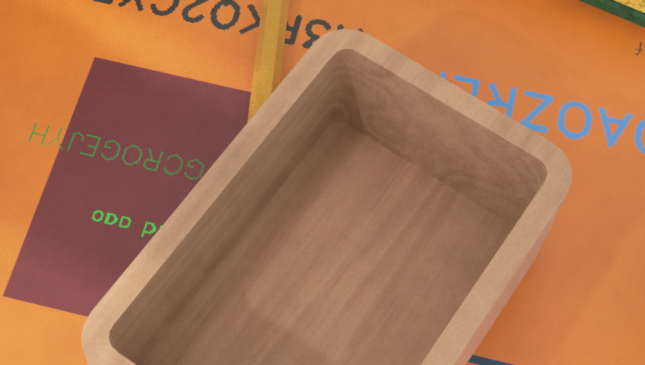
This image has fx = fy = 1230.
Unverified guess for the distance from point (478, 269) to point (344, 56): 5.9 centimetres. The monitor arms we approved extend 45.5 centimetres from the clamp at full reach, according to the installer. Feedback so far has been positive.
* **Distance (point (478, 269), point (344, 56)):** 7.4 centimetres
